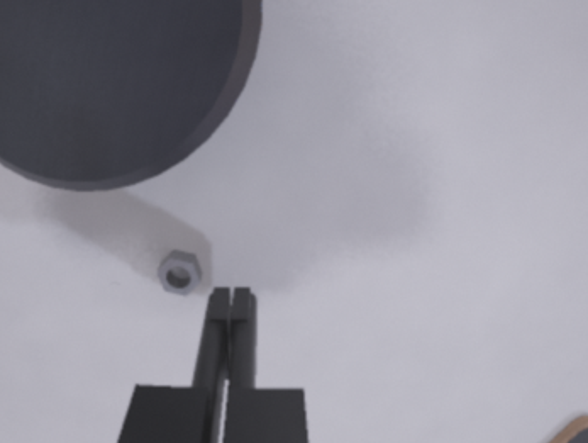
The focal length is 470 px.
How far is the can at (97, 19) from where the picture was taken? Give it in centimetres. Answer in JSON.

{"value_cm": 9}

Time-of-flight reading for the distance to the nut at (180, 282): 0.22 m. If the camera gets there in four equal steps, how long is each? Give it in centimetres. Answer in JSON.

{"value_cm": 5.5}

